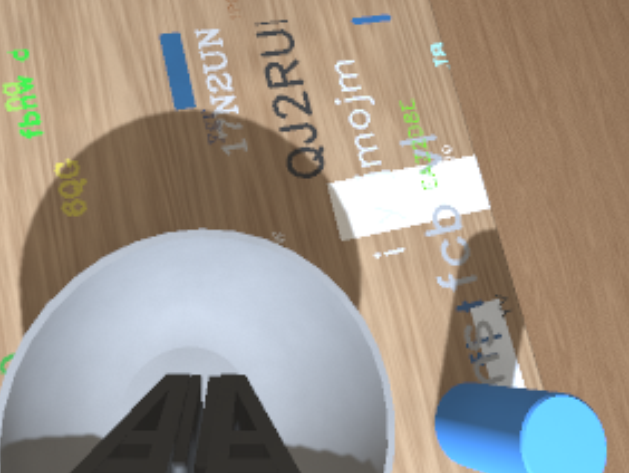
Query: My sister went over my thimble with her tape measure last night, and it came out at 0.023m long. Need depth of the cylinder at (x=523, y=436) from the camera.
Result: about 0.269m
